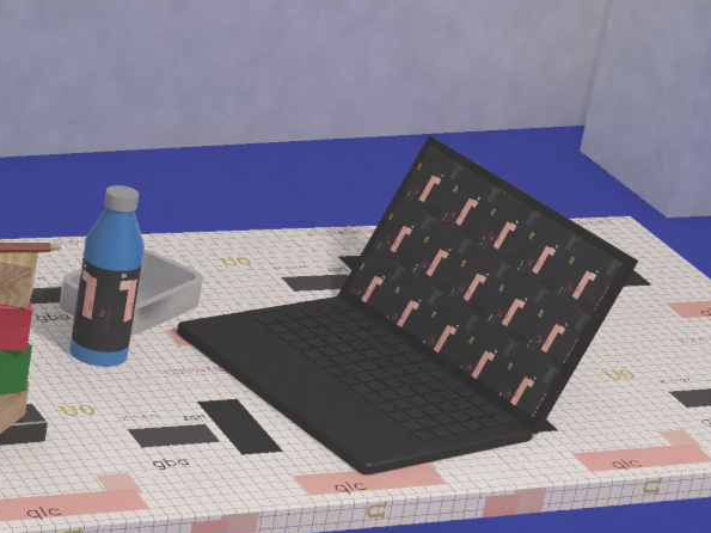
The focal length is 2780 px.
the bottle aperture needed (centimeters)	5
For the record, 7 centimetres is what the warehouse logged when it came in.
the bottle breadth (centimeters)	7
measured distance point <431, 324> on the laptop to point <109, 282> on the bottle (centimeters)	44
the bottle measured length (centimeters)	22
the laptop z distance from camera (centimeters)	351
